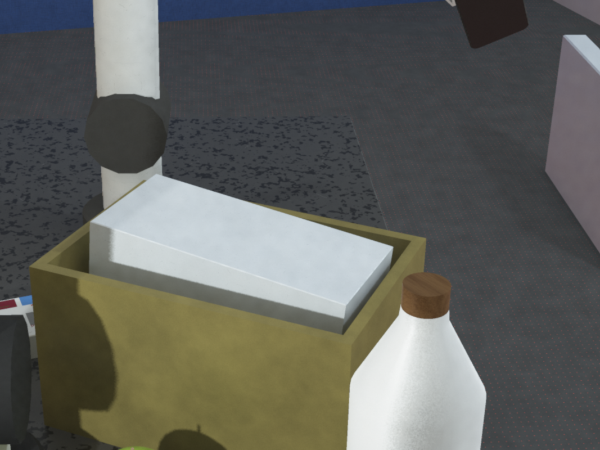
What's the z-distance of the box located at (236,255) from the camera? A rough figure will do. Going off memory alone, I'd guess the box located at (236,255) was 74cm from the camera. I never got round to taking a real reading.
~99cm
